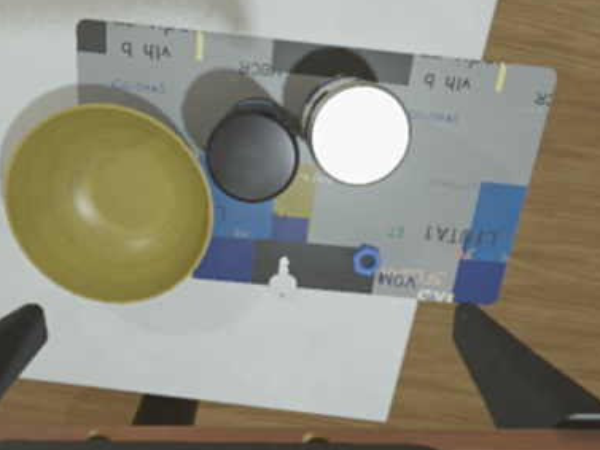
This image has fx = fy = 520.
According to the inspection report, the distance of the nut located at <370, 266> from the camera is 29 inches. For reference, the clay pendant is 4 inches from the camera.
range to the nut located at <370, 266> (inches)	29
